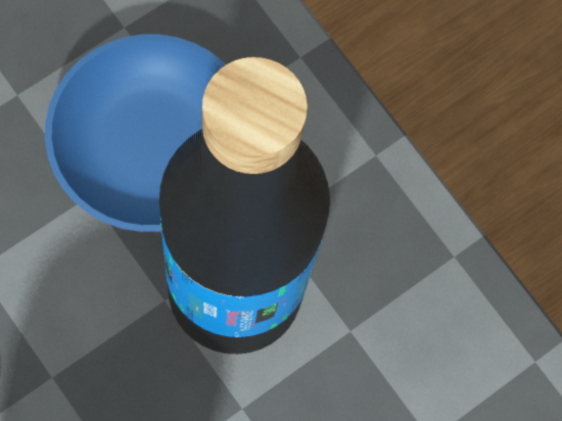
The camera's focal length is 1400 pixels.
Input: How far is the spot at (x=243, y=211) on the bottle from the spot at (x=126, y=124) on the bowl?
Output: ~20 cm.
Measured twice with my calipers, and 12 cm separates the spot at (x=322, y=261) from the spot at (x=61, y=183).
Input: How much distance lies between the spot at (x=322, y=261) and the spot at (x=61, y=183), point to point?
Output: 12 cm.
